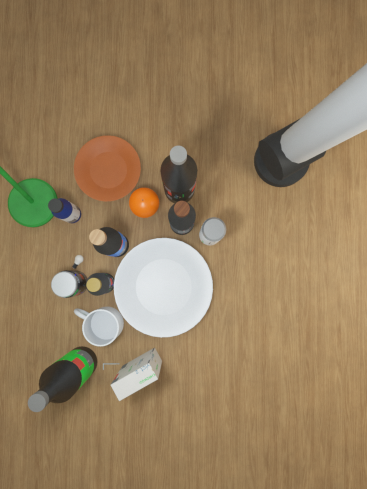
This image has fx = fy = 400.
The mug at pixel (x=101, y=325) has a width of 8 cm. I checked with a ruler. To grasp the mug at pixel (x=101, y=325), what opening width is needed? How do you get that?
Real size = 8.0 cm (from the question)
Answer: 8.0 cm
